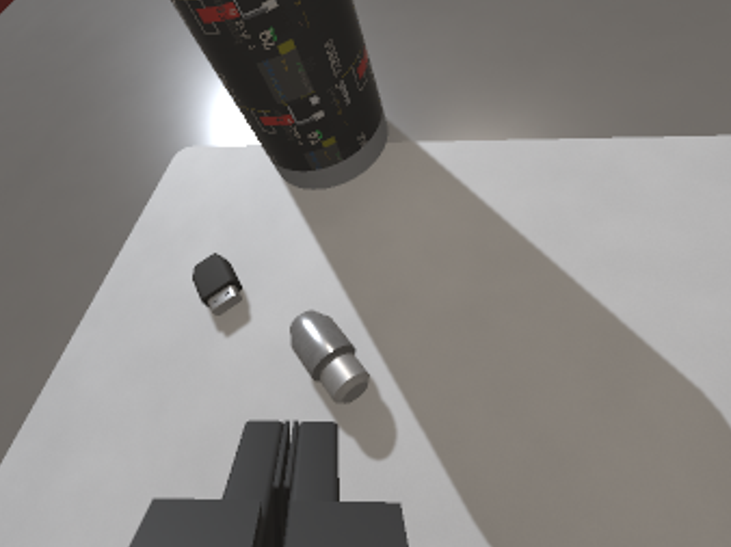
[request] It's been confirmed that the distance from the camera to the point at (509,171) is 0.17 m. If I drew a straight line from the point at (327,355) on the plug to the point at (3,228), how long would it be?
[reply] About 0.238 m
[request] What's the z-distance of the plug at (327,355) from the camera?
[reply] About 0.135 m
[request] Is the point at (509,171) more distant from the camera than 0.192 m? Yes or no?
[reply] No
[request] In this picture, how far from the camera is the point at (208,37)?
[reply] About 0.129 m
